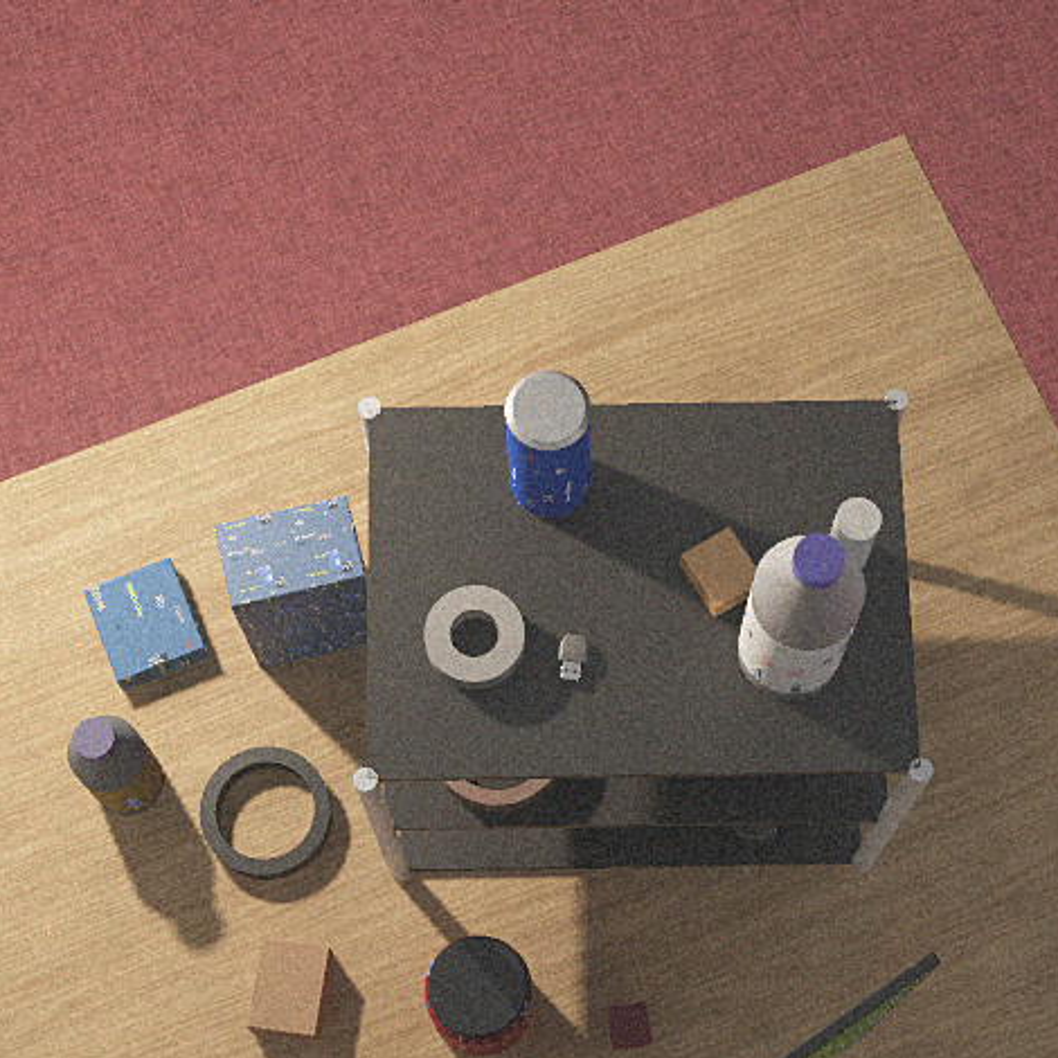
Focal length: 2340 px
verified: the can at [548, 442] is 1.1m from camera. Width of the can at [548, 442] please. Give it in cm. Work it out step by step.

Depth = 110.0 cm (given)
Opposite edges: (507, 443), (588, 443)
Size in pixels = 588 - 507 = 81 px
Physical size = depth × size in pixels / focal length = 110.0 × 81 / 2340 = 3.8 cm
